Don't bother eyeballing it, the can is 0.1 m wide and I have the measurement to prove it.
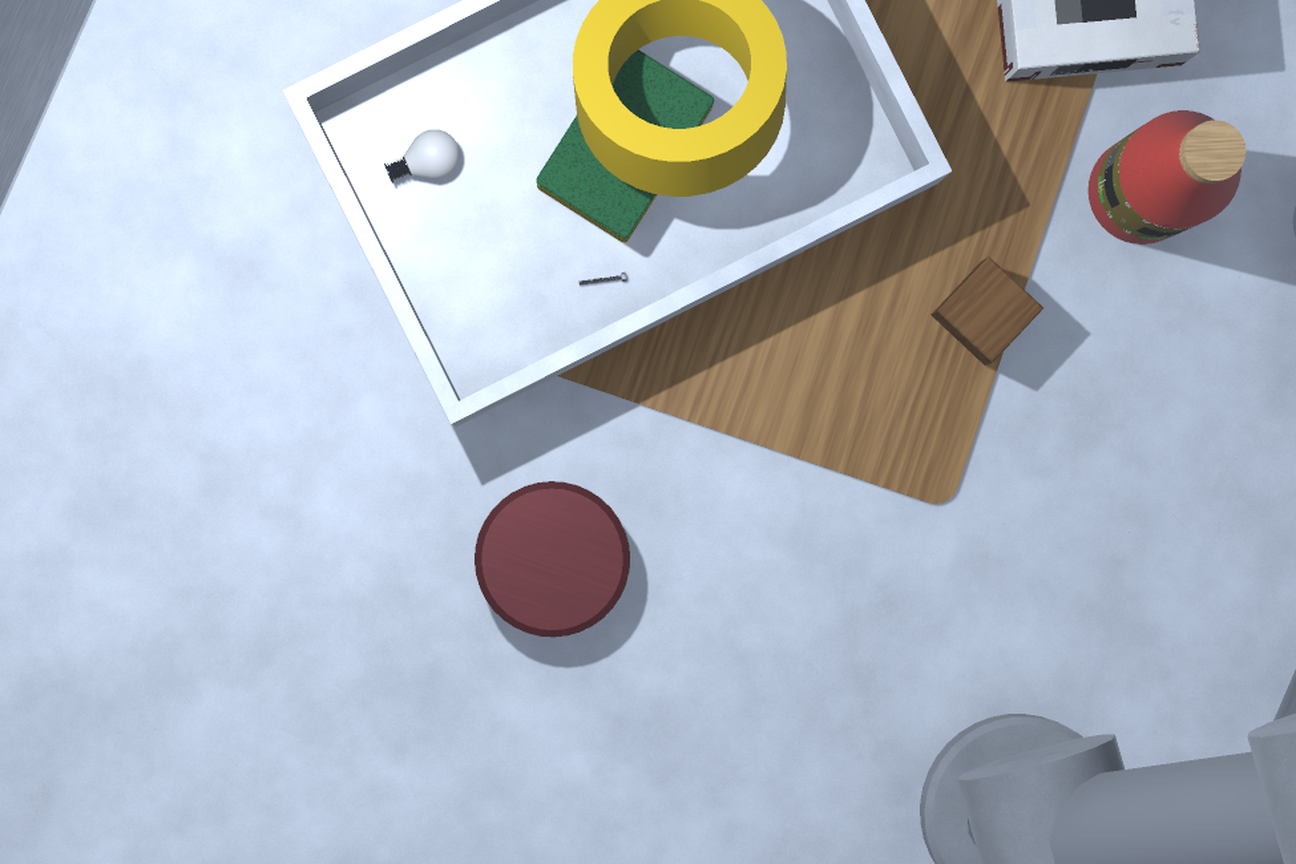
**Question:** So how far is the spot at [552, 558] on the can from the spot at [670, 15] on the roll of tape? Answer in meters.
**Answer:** ~0.36 m

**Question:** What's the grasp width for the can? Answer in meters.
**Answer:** 0.1 m

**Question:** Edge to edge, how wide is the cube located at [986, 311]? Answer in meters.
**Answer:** ~0.05 m

